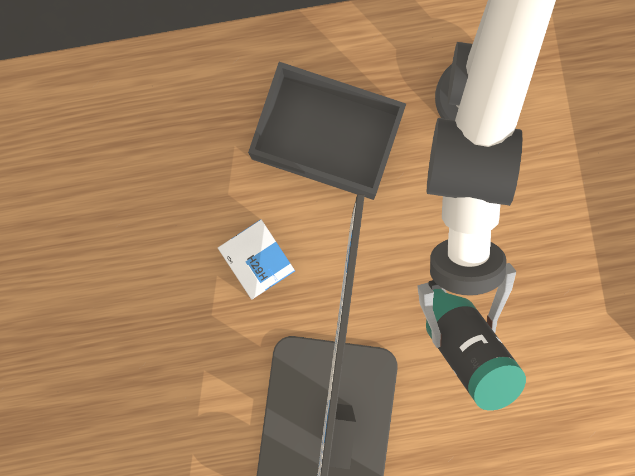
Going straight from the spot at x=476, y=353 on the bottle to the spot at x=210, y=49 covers 2.1ft.
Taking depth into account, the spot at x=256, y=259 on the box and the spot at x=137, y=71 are 1ft apart.
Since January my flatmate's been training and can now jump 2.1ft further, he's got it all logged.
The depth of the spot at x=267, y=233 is 6.2ft.
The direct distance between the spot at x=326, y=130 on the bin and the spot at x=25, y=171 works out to 1.4ft.
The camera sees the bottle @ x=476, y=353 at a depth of 5ft.
